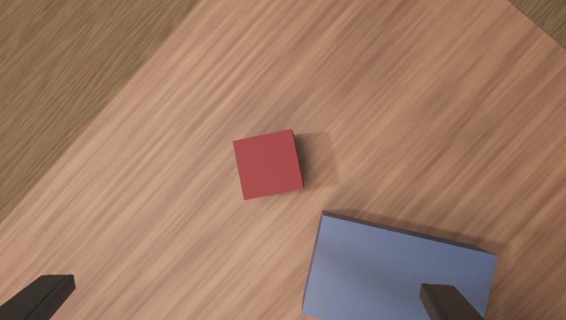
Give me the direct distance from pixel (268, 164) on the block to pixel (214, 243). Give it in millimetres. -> about 56 mm
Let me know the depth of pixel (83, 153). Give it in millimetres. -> about 207 mm
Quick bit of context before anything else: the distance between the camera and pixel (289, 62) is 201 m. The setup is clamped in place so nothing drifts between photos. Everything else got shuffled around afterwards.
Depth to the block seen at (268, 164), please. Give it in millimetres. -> about 174 mm
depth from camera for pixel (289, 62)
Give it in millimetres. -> I think there's been a mix-up: it looks like 201 mm, not 201 m.
